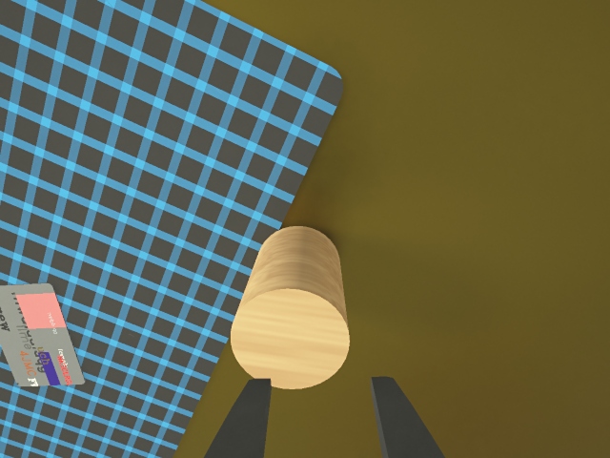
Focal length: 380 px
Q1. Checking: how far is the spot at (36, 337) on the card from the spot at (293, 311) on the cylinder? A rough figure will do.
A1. 22 cm

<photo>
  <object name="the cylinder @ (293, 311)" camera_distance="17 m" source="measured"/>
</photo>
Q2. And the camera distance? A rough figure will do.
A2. 17 m can't be right. It looks like about 17 cm.

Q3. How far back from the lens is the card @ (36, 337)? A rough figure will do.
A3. 27 cm

